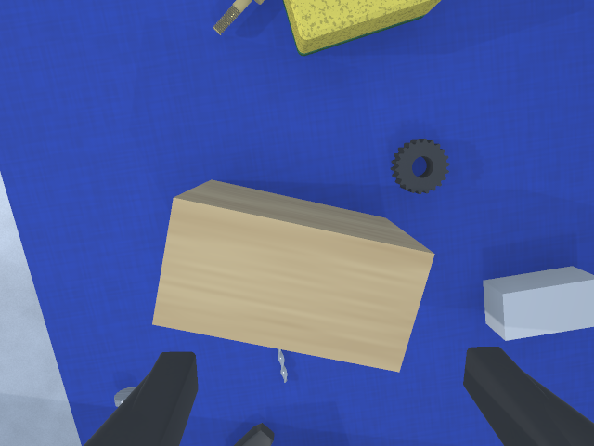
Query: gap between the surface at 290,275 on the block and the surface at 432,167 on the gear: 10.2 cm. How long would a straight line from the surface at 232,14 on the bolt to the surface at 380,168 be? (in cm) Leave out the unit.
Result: 10.3
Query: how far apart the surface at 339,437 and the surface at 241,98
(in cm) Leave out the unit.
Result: 20.3
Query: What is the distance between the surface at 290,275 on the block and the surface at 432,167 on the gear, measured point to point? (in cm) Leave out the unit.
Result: 10.2
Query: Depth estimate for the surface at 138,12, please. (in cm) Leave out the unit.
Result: 18.9
